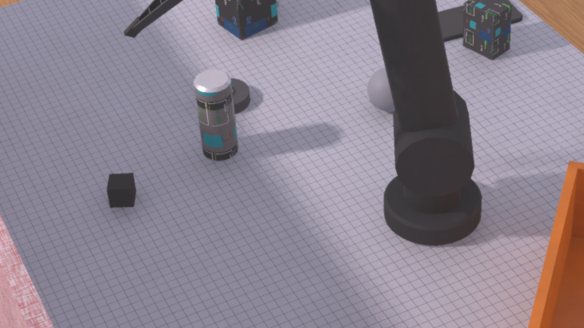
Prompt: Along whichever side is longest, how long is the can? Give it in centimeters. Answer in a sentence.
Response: I make the can about 14cm.

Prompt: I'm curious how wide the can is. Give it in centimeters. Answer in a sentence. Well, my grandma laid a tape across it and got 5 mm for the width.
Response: 5 mm can't be right. It looks like about 5cm.

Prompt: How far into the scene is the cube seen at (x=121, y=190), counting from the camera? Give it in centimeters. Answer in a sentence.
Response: It's roughly 190cm from the lens.

